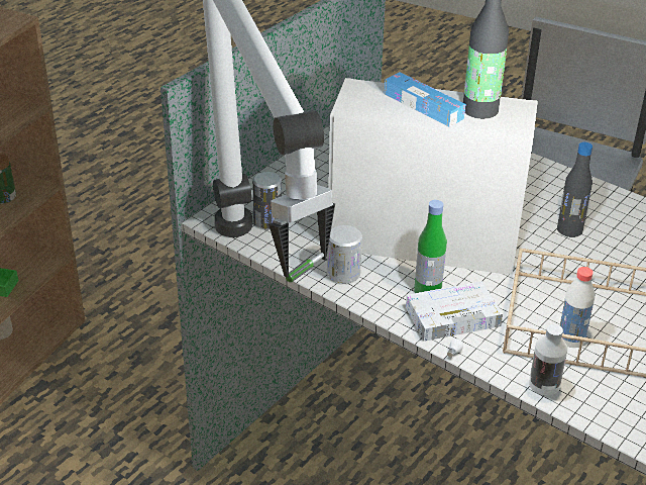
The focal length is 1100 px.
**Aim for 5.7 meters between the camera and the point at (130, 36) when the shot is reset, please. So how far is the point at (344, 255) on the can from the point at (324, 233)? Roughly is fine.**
It comes to 0.3 meters.

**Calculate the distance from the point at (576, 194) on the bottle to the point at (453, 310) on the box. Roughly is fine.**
Approximately 0.4 meters.

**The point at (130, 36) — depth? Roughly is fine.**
About 5.2 meters from the camera.

